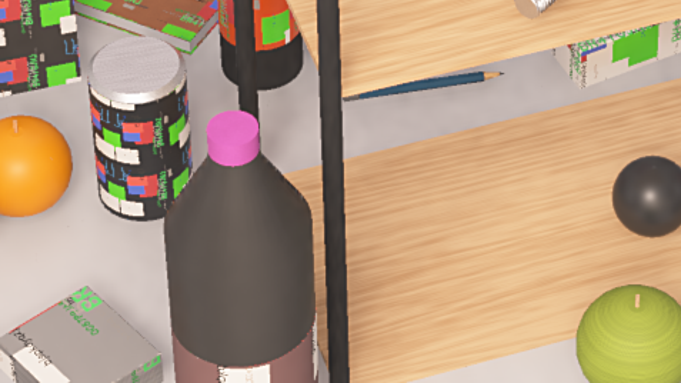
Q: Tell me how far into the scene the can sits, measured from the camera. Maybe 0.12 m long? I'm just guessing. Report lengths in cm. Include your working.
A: Physical size ~ 13.1 cm
Endpoints: (133, 38), (150, 220)
Size in pixels = sqrt((150 - 133)**2 + (220 - 38)**2) = 183 px
Focal length ~ 3170 px
Depth = focal length * physical size / size in pixels = 3170 * 13.1 / 183 = 226.9 cm
